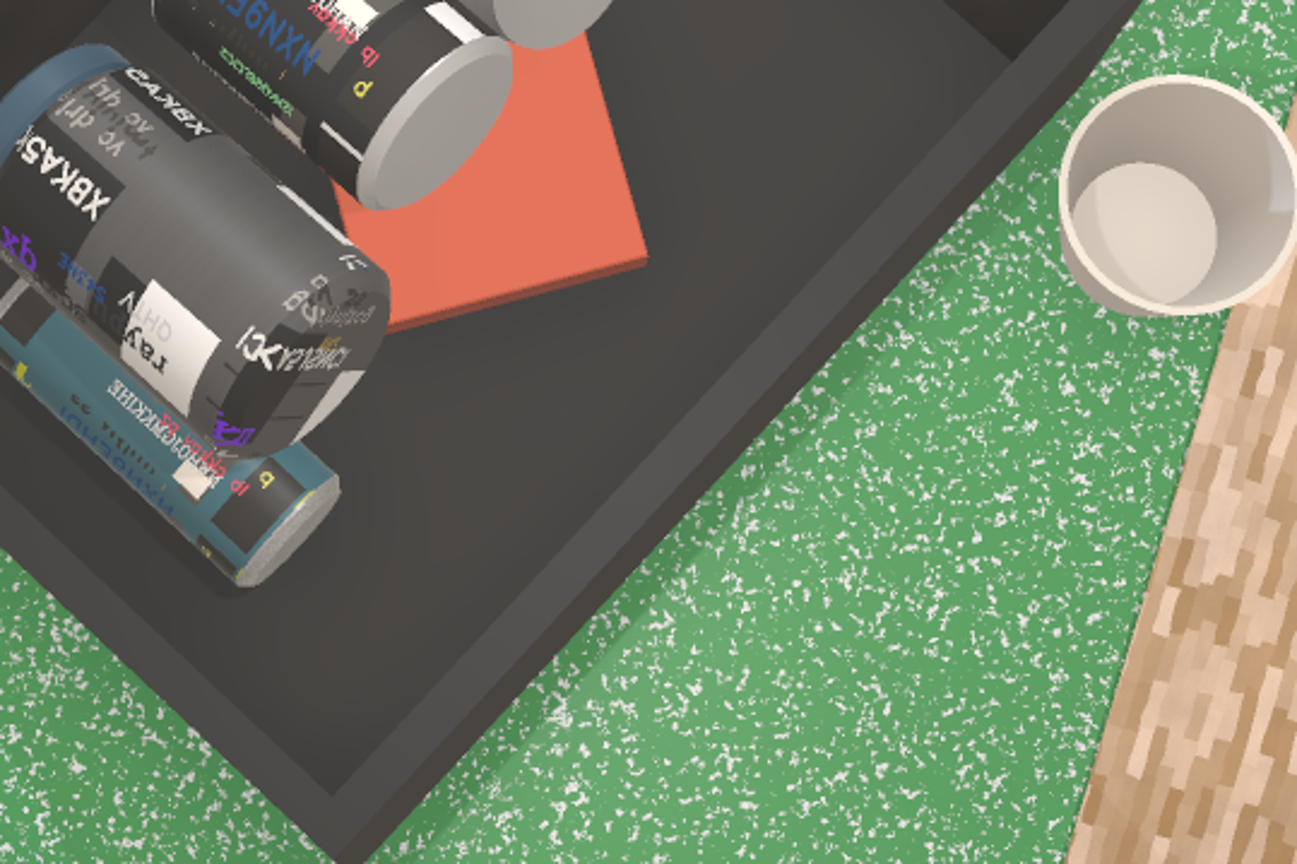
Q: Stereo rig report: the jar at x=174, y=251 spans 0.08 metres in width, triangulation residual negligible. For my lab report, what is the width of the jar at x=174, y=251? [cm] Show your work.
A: Actual size ≈ 8.0 cm (as stated)
No estimate is needed, so the answer is 8.0 cm.
